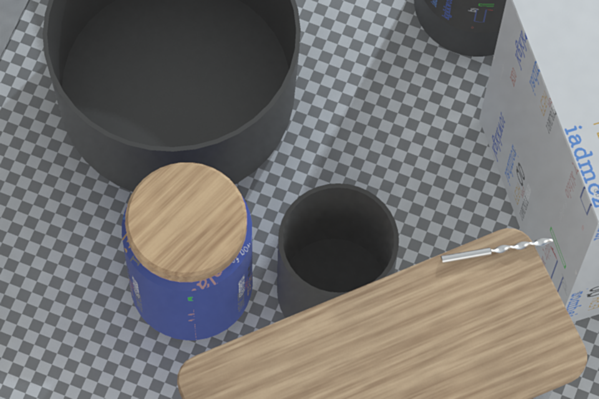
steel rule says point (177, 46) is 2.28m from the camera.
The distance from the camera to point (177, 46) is 2.28m.
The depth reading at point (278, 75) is 2.27m.
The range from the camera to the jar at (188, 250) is 2.02m.
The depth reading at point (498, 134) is 2.2m.
